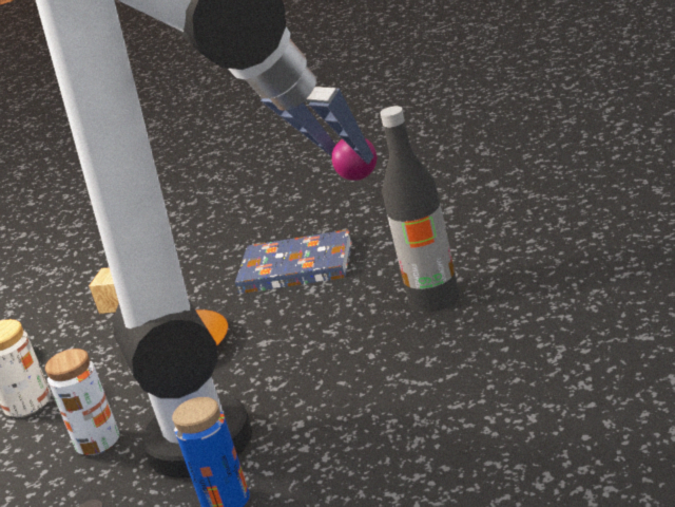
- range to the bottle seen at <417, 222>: 1.82 m
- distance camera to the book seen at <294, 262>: 2.07 m
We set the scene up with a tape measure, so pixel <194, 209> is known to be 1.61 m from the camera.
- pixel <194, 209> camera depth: 1.61 m
